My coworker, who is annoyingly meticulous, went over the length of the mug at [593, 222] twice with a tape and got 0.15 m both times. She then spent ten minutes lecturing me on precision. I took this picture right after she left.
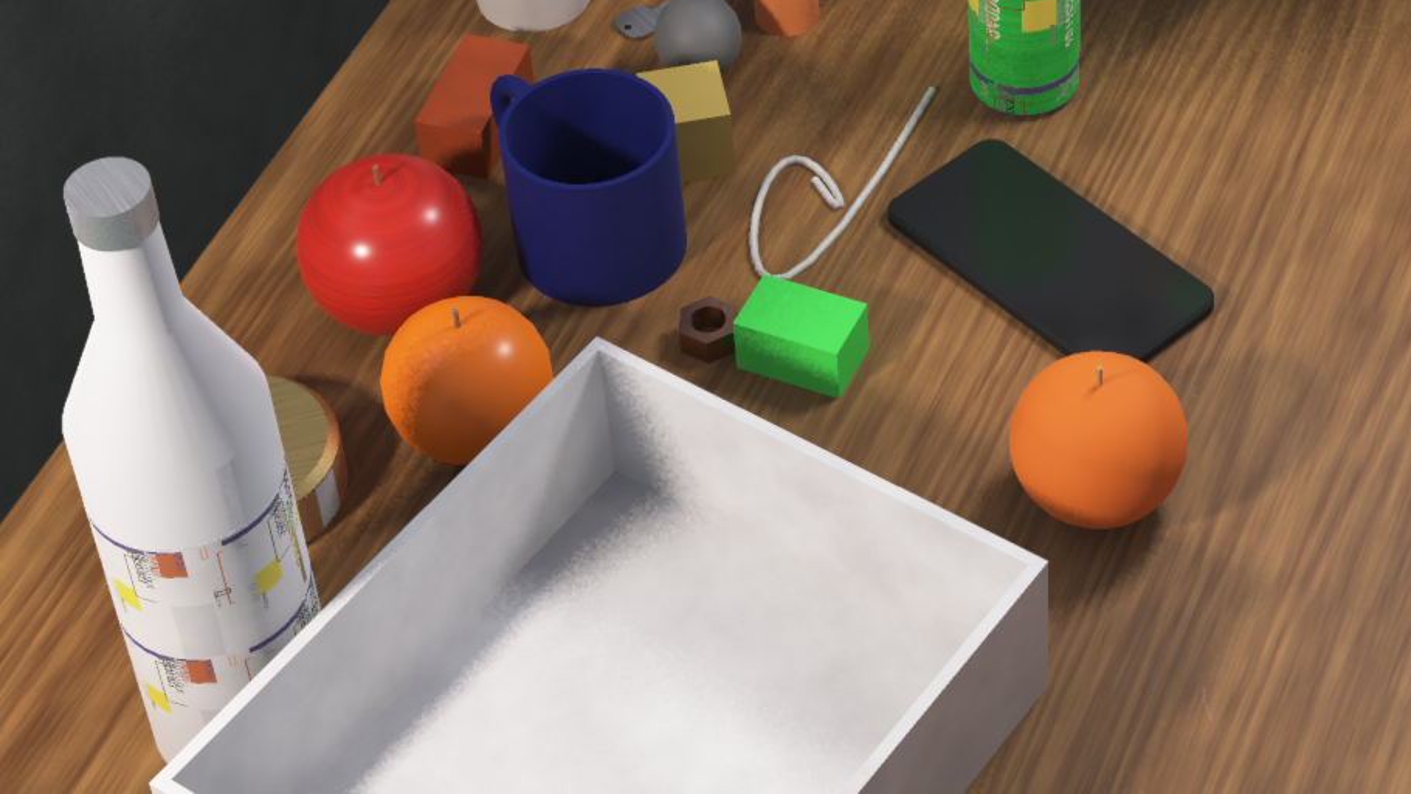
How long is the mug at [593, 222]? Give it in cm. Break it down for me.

Physical size ~ 15.0 cm (from the question)
Answer: 15.0 cm
